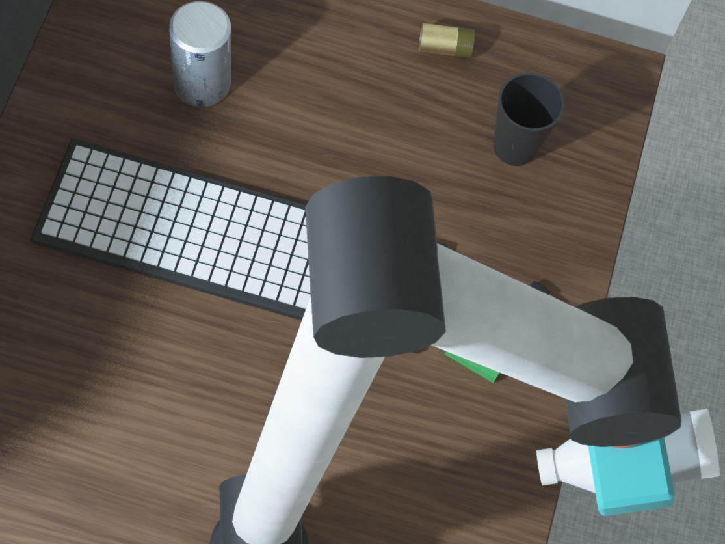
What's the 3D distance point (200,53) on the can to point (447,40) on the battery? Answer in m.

0.304

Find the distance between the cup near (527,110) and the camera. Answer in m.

1.694

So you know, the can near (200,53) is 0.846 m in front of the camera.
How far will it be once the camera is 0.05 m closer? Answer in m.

0.796

